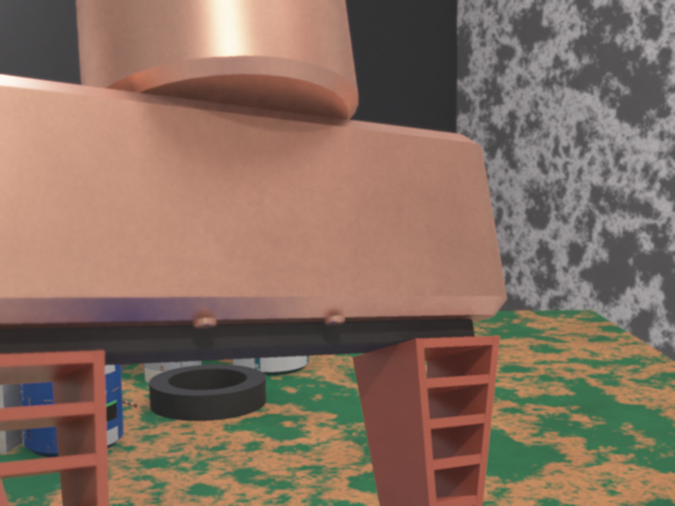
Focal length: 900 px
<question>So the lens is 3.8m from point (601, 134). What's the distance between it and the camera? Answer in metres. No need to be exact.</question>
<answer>3.8m</answer>
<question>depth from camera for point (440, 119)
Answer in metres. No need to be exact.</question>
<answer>approx. 4.57m</answer>
